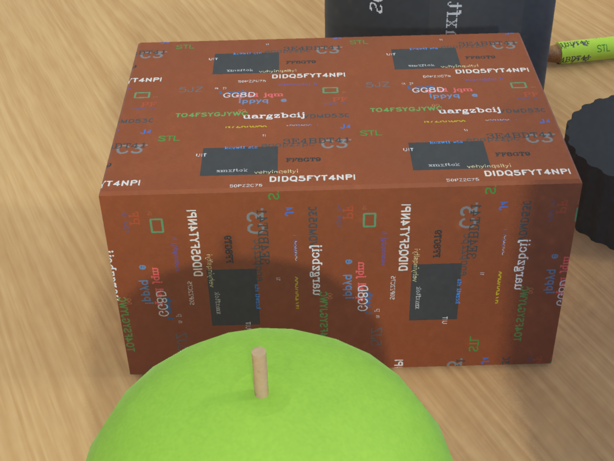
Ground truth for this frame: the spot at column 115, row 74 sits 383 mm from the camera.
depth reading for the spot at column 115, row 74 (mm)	383
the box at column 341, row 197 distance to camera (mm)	221
